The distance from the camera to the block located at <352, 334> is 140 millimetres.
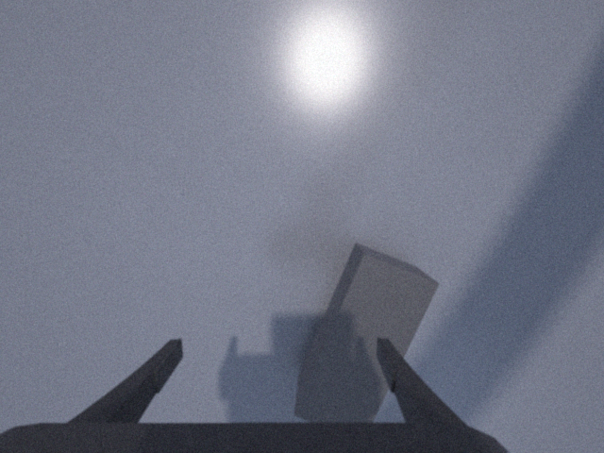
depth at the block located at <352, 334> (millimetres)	140
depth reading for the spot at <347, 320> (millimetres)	139
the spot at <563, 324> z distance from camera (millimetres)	165
